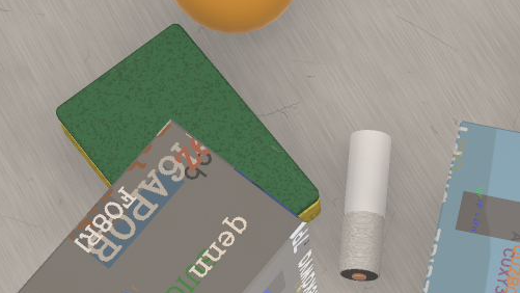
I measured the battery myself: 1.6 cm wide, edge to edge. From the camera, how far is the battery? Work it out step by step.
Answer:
Physical size ≈ 1.6 cm (your figure)
Opposite edges: (344, 203), (386, 207)
Apparent size = sqrt((386 - 344)^2 + (207 - 203)^2) = 42 px
Focal length ≈ 2140 px
Depth = focal length * physical size / apparent size = 2140 * 1.6 / 42 = 81.5 cm
